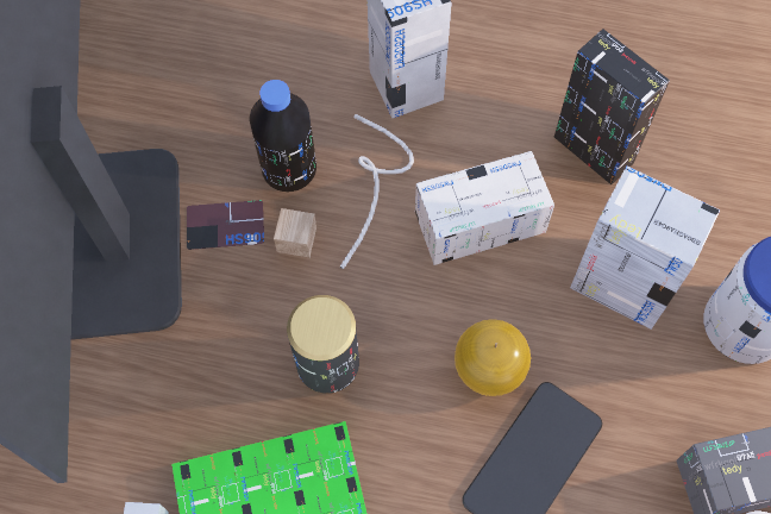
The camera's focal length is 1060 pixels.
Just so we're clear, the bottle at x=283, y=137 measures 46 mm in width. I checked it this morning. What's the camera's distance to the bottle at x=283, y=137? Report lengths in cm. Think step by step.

Physical size = 4.6 cm (given)
Edge pixels: (255, 140), (311, 130)
Size in pixels = sqrt((311 - 255)^2 + (140 - 130)^2) = 57 px
Distance = focal length * physical size / size in pixels = 1060 * 4.6 / 57 = 85.5 cm
